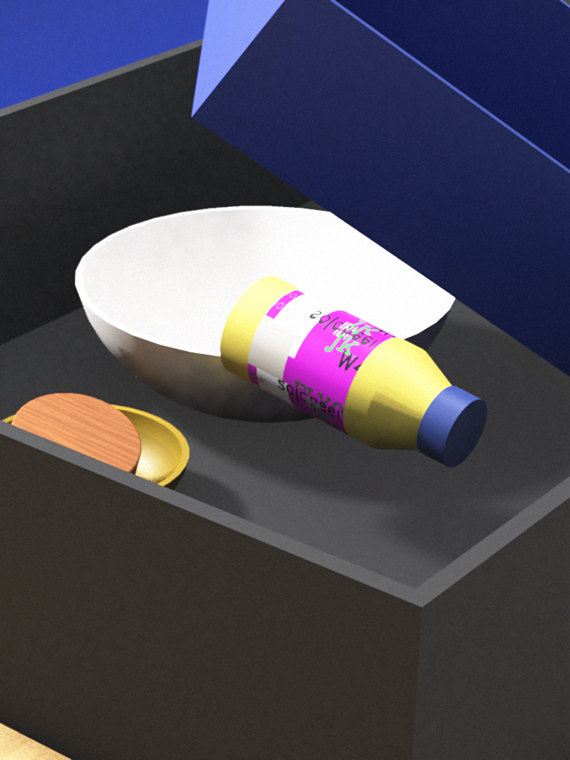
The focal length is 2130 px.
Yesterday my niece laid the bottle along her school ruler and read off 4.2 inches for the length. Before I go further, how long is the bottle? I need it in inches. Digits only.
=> 4.2
